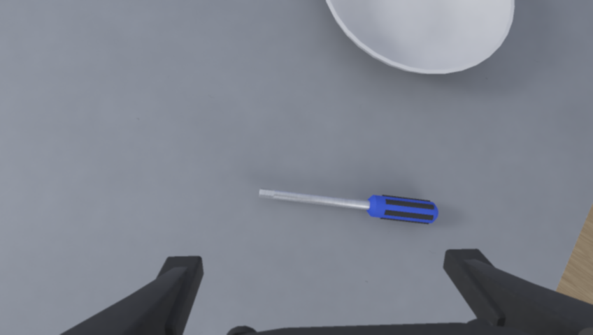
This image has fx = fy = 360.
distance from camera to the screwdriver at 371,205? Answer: 24.9 centimeters
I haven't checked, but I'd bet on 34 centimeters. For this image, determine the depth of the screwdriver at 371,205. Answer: 24.9 centimeters
